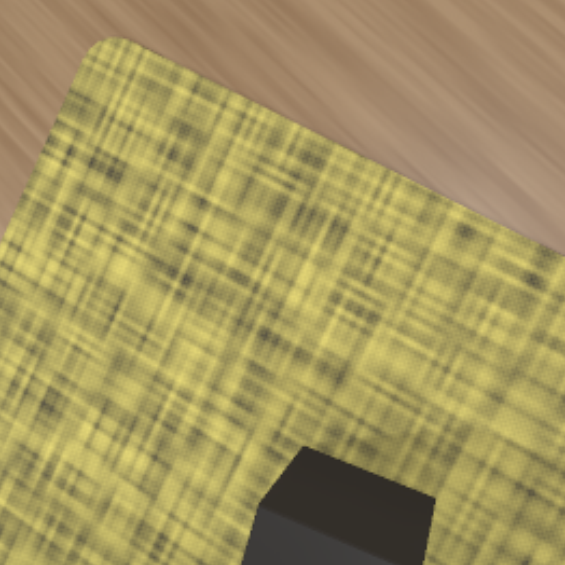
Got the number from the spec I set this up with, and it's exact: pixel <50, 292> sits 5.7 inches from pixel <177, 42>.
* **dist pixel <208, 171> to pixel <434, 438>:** 6.4 inches.
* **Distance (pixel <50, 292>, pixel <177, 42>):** 5.7 inches.
